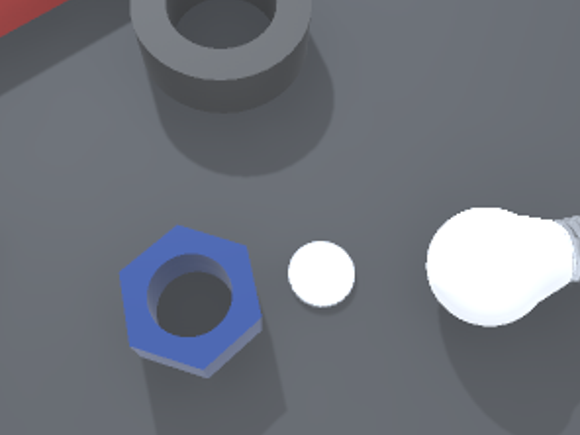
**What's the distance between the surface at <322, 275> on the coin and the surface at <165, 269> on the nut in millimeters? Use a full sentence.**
The direct distance between the surface at <322, 275> on the coin and the surface at <165, 269> on the nut works out to 42 millimetres.

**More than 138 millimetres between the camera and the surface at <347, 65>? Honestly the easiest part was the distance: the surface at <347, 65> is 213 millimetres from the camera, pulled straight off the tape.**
yes

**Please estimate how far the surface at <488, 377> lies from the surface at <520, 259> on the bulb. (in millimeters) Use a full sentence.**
From the surface at <520, 259> on the bulb to the surface at <488, 377> it is 38 millimetres.

